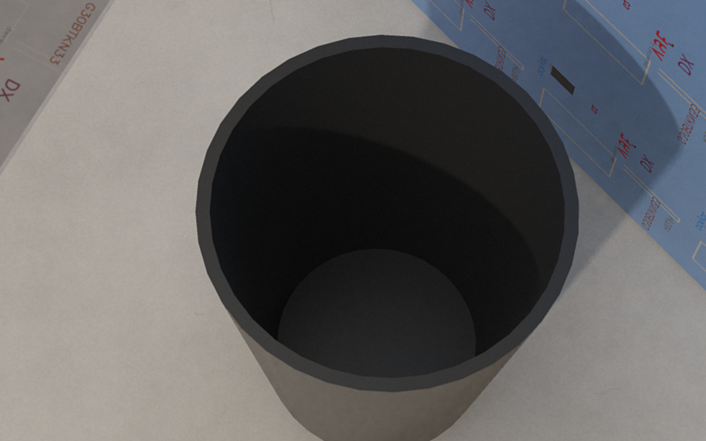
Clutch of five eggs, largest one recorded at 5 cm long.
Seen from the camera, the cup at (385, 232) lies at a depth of 50 cm.
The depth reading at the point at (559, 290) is 41 cm.
